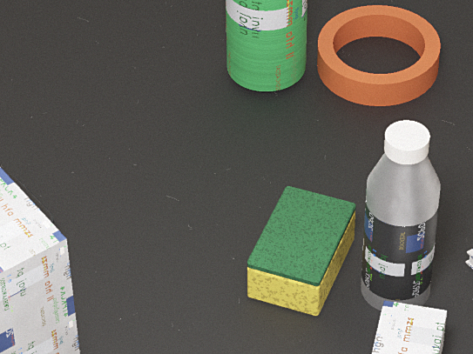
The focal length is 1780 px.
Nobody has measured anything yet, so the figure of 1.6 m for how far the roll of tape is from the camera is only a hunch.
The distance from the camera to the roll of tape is 1.45 m.
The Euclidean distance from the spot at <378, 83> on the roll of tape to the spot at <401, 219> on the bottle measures 0.24 m.
